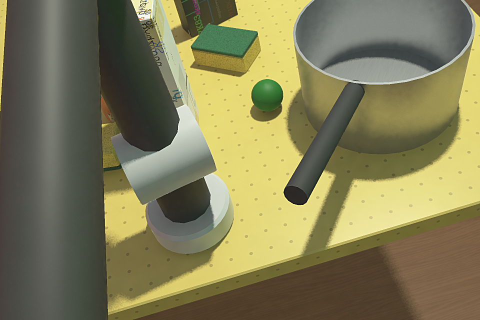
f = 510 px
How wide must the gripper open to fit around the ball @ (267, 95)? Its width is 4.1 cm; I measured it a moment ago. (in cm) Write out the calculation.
True span = 4.1 cm (given)
So the width is 4.1 cm.
